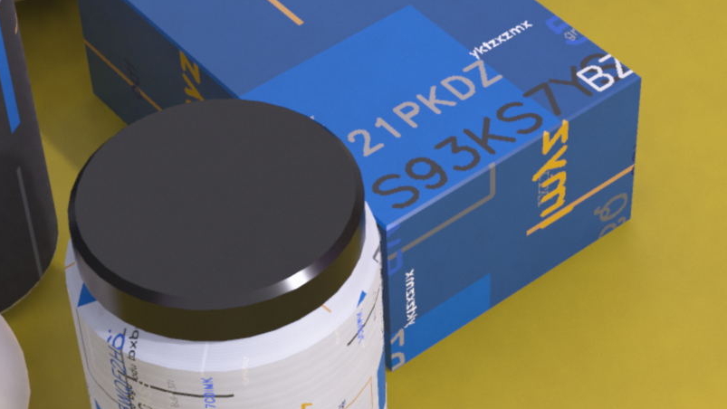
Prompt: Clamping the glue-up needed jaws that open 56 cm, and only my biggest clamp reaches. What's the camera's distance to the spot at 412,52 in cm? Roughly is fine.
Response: Seen from the camera, the spot at 412,52 lies at a depth of 61 cm.

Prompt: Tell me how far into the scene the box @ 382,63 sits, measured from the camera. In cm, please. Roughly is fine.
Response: The distance between the lens and the box @ 382,63 is 60 cm.

